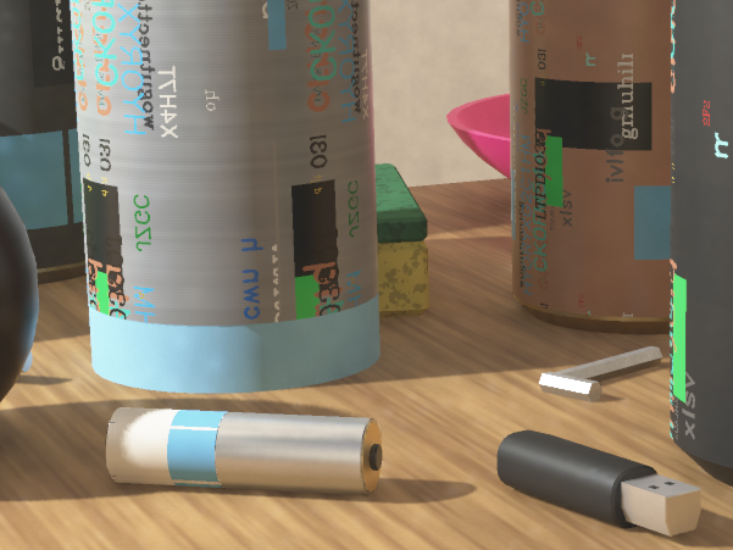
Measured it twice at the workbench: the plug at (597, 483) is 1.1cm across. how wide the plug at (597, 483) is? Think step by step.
Actual span = 1.1 cm (your figure)
So the width is 1.1 cm.
